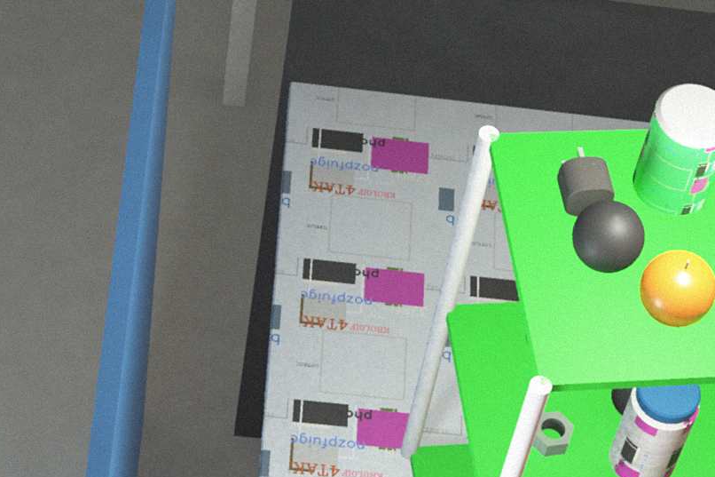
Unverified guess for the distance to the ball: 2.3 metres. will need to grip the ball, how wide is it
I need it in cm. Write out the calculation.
Depth ≈ 214.4 cm
Opposite edges: (571, 236), (645, 236)
Apparent size = 645 − 571 = 74 px
Focal length ≈ 2400 px
Physical size = depth × apparent size ÷ focal length = 214.4 × 74 ÷ 2400 = 6.6 cm
